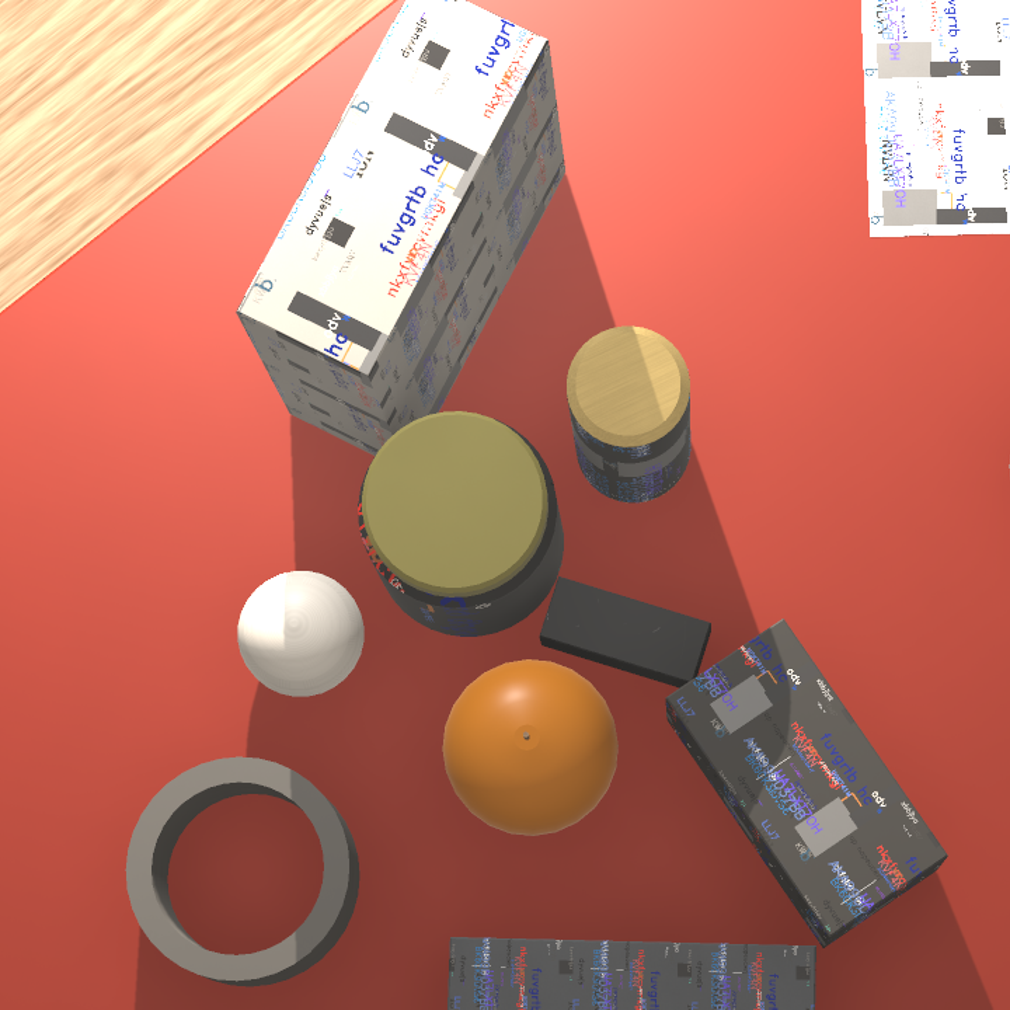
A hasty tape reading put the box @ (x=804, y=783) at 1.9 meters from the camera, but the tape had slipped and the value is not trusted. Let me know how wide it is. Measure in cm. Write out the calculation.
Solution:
Distance ~ 150.6 cm
Endpoints: (740, 825), (866, 739)
Size in pixels = sqrt((866 - 740)**2 + (825 - 739)**2) = 153 px
Focal length ~ 3470 px
Actual size = distance * size in pixels / focal length = 150.6 * 153 / 3470 = 6.6 cm
